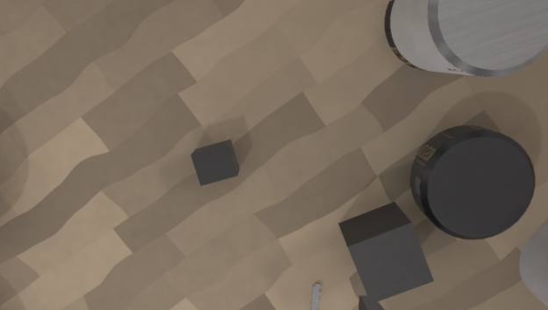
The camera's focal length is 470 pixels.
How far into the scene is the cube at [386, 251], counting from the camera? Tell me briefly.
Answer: About 348 mm.
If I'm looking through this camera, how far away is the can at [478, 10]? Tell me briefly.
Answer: It's about 254 mm away.
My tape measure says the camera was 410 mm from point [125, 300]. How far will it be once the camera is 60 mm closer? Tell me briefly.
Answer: That would be 350 mm.
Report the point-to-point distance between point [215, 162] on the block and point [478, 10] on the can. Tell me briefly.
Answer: 204 mm
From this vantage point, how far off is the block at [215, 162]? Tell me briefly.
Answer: 360 mm.
